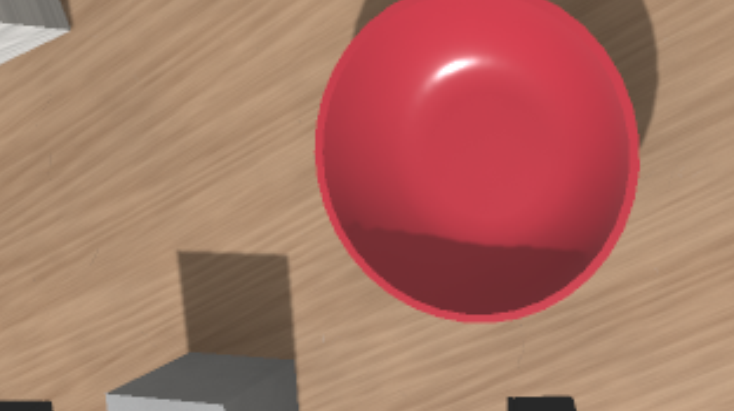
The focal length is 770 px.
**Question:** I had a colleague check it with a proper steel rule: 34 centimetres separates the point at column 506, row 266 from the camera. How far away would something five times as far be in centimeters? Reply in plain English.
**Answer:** It works out to 170 centimetres.

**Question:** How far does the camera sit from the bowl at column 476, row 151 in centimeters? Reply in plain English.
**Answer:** The depth is 34.8 centimetres.

